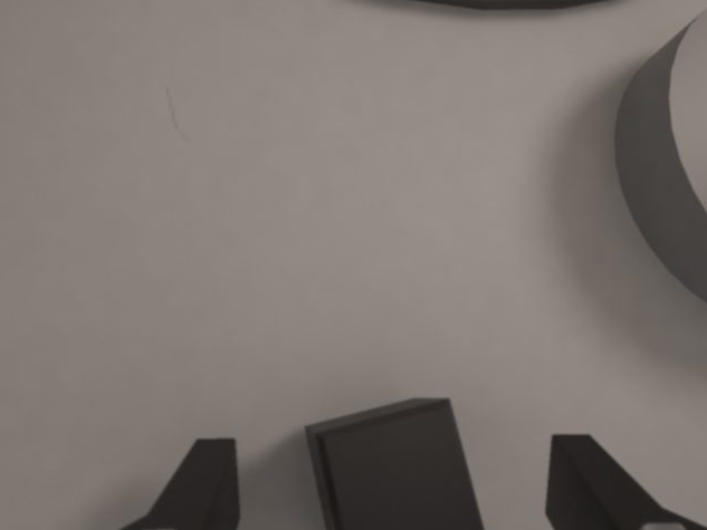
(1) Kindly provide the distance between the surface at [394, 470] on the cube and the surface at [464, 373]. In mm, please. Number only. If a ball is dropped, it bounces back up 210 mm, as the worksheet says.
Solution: 45
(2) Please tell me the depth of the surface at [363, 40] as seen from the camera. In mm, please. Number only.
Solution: 163
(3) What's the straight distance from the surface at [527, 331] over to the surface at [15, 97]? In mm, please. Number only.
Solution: 153
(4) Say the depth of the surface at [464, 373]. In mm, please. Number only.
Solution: 143
